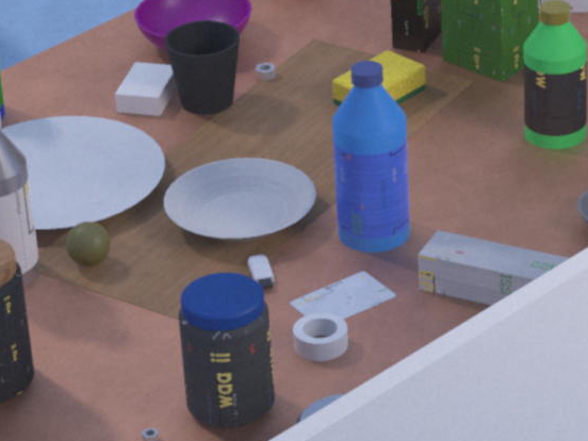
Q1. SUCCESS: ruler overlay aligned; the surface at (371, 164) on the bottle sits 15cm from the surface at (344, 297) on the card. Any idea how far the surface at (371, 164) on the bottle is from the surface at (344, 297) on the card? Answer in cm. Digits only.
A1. 15

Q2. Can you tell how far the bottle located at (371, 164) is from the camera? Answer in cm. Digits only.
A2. 298

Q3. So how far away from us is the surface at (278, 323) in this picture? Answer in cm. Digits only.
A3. 294

